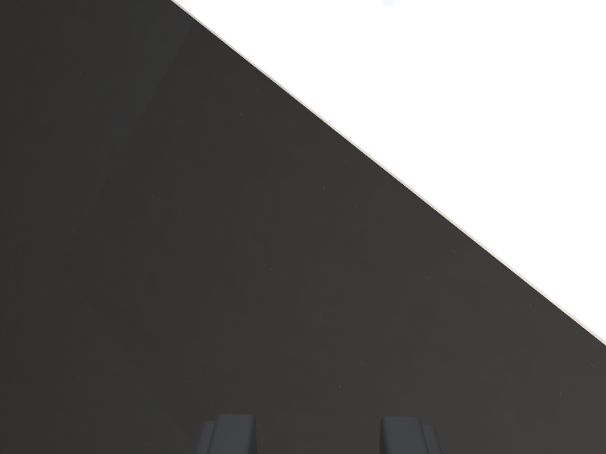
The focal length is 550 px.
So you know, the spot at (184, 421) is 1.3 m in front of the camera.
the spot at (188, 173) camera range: 1.3 m
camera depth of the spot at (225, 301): 1.3 m
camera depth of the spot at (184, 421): 1.3 m
